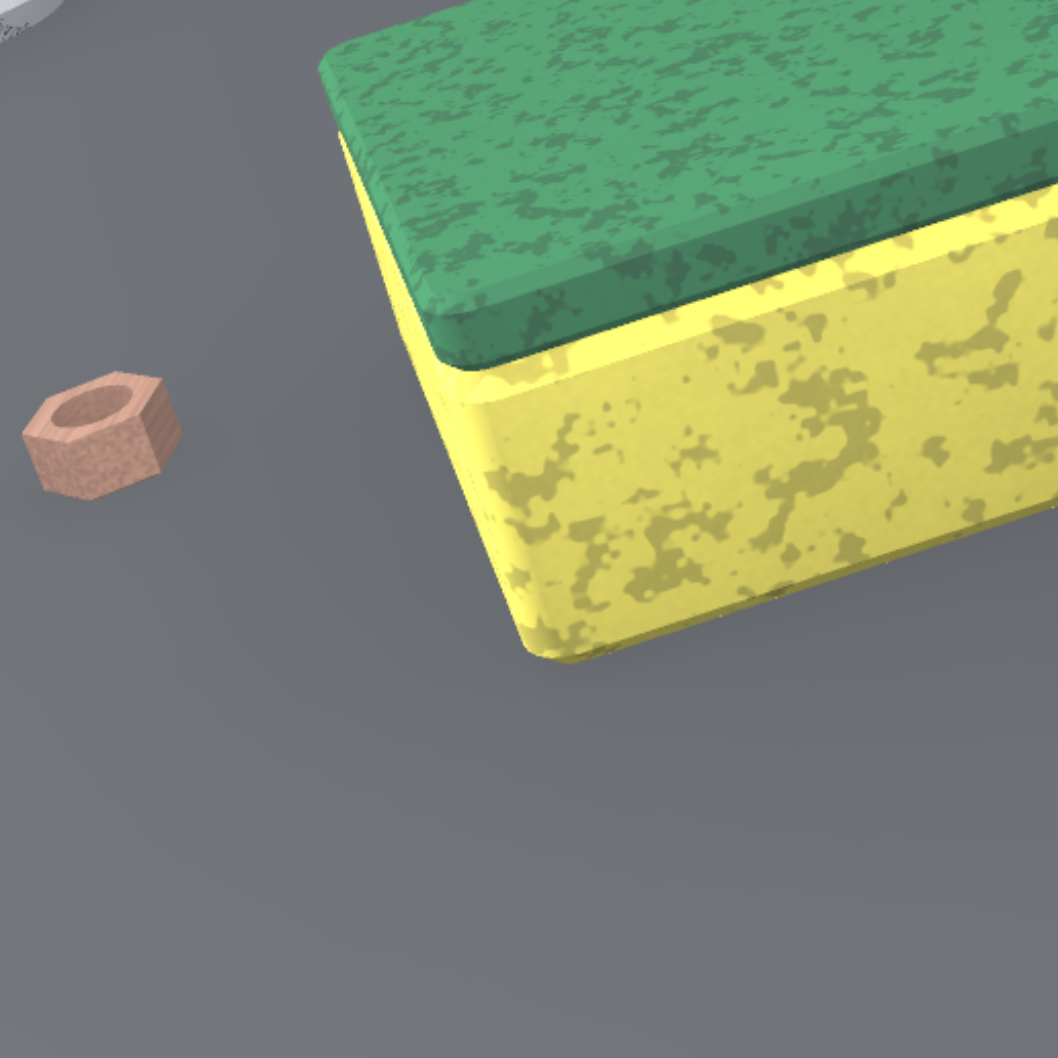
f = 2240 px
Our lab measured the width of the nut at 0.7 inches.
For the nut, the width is 0.7 inches.
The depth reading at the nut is 10.3 inches.
